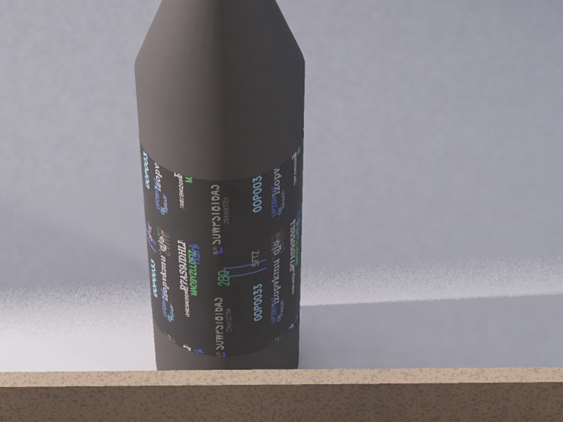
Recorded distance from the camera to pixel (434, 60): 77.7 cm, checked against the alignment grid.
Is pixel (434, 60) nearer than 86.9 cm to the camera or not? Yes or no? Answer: Yes.
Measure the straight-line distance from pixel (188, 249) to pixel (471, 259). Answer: ~17.9 cm.
